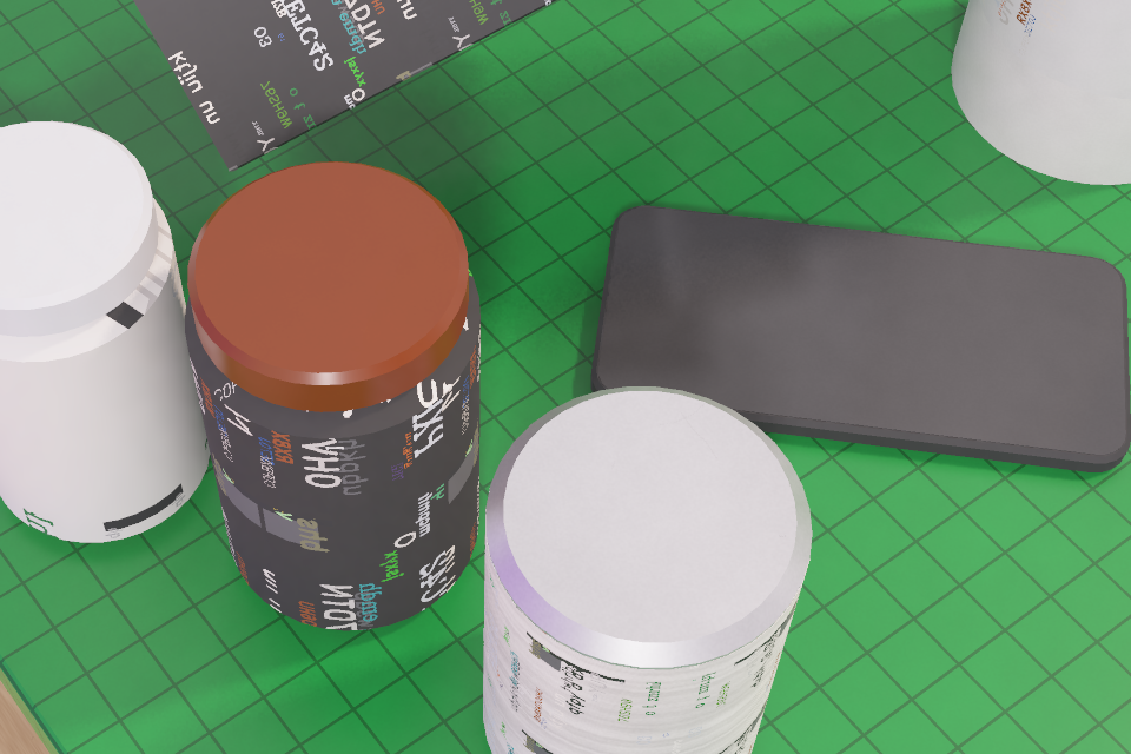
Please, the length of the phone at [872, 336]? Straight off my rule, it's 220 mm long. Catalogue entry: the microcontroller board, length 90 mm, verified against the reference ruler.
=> 220 mm
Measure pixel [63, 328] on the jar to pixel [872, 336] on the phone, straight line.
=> 348 mm
